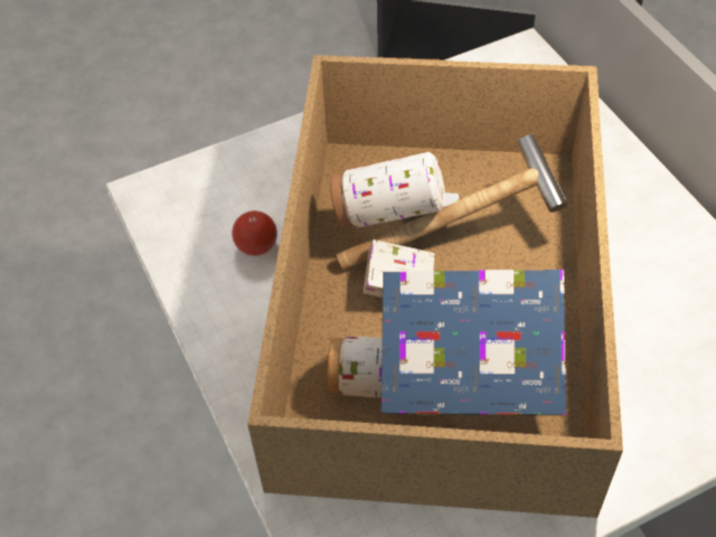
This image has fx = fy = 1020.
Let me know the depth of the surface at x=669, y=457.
125cm
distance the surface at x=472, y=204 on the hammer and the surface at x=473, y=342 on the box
27.4cm
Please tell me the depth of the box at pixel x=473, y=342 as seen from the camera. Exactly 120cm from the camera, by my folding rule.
120cm
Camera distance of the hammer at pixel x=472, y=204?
141.2cm
